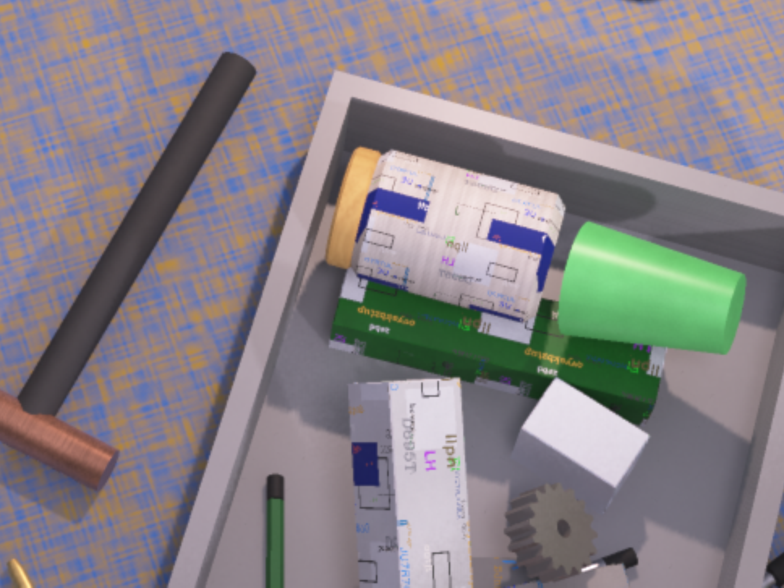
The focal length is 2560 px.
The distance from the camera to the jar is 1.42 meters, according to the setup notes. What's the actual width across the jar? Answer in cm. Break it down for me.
Distance = 142.0 cm (your figure)
Endpoints: (426, 295), (461, 168)
Apparent span = √((461 − 426)² + (295 − 168)²) = 132 px
Actual span = distance × apparent span / focal length = 142.0 × 132 / 2560 = 7.3 cm
